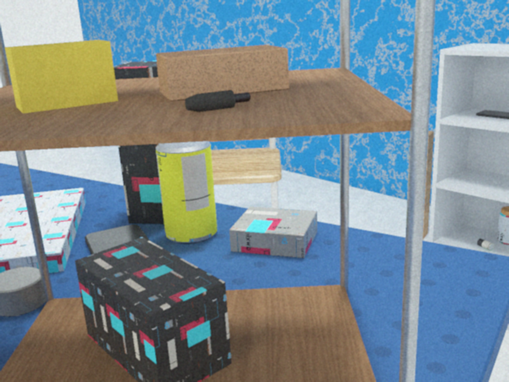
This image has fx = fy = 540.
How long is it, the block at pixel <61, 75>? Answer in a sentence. The true length of the block at pixel <61, 75>, not its pixel size, is 6.3cm.
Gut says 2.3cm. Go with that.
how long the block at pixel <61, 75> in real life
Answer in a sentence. Along its longest axis, the block at pixel <61, 75> measures 6.3cm.
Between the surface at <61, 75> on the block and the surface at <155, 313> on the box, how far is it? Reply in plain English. Straight-line distance, the surface at <155, 313> on the box to the surface at <61, 75> on the block: 16.9cm.
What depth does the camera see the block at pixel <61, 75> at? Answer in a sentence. The distance between the lens and the block at pixel <61, 75> is 34.3cm.
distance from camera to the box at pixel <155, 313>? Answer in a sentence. Relative to the camera, the box at pixel <155, 313> sits at a depth of 37.3cm.
